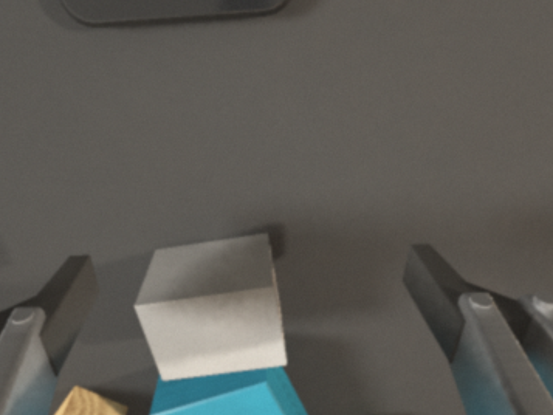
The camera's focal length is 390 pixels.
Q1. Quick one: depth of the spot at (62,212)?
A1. 5.7 inches

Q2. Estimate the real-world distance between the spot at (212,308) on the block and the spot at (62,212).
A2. 2.8 inches

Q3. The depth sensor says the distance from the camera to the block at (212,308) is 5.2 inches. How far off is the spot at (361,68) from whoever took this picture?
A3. 5.4 inches

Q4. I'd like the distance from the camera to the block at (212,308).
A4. 5.2 inches

